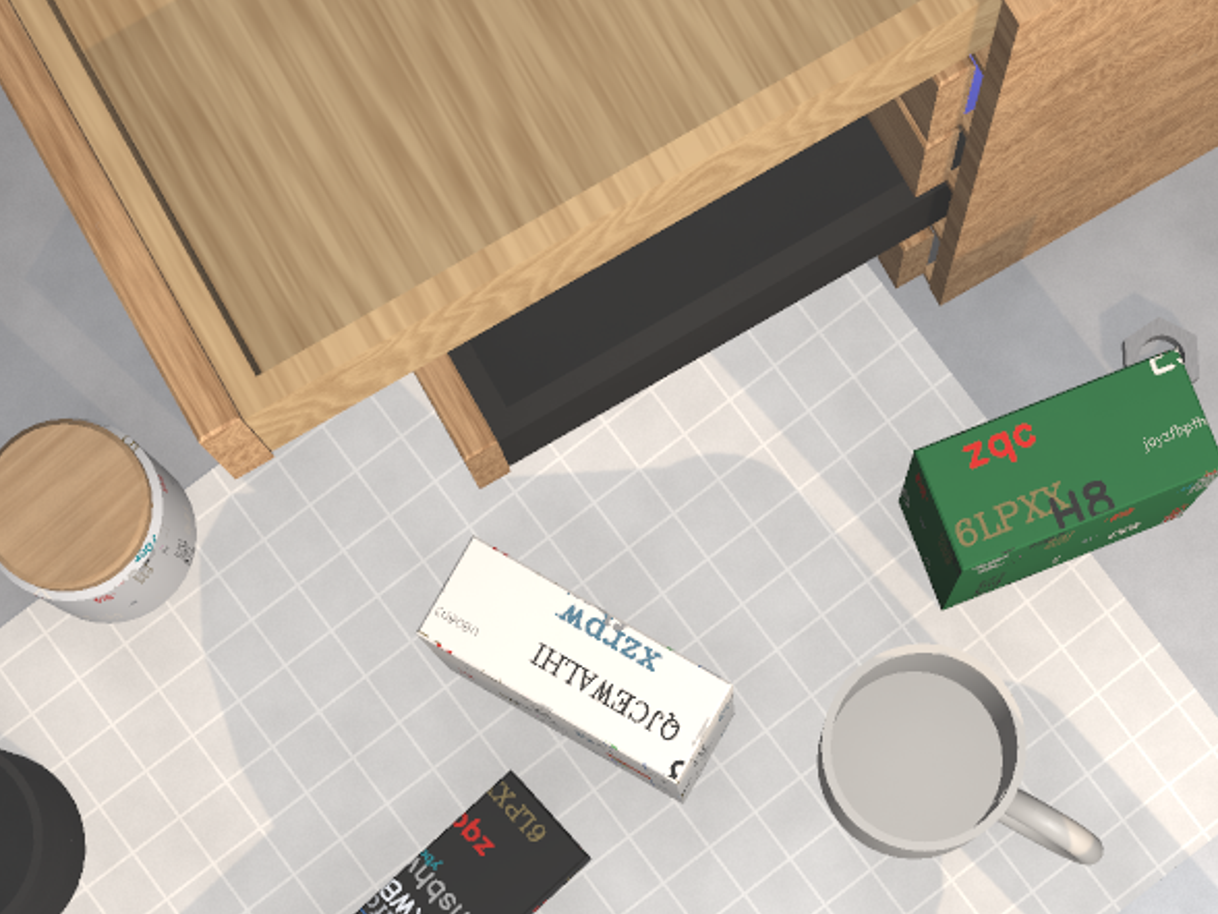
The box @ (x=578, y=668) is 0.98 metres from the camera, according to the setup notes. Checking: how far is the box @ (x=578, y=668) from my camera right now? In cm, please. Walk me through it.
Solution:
Distance = 98.0 cm (given)
So the depth is 98.0 cm.
